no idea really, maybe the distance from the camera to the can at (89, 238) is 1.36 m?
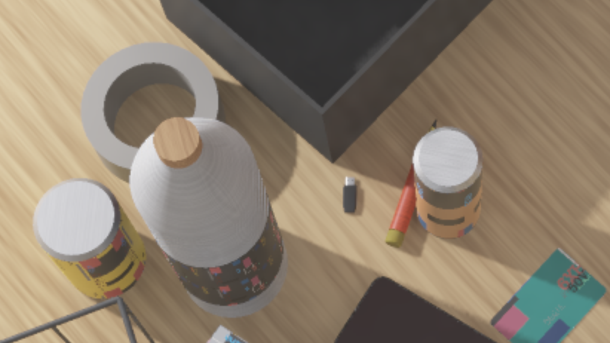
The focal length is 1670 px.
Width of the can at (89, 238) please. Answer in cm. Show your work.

Distance from the camera ≈ 125.6 cm
Endpoints: (57, 263), (123, 213)
Apparent span = √((123 − 57)² + (263 − 213)²) = 83 px
Real span = distance from the camera × apparent span / focal length = 125.6 × 83 / 1670 = 6.2 cm
